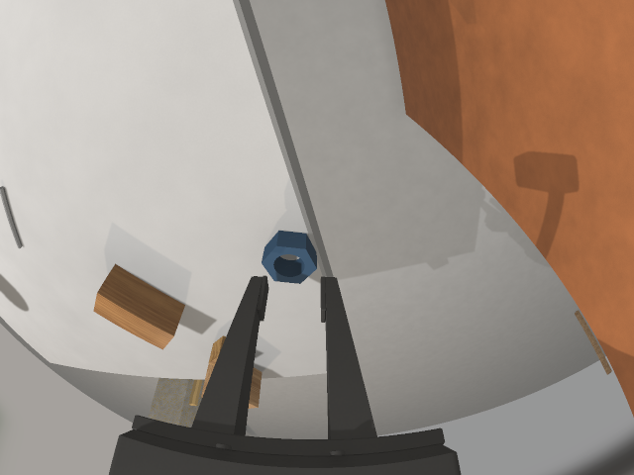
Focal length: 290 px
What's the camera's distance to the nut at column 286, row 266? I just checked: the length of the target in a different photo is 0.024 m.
0.161 m

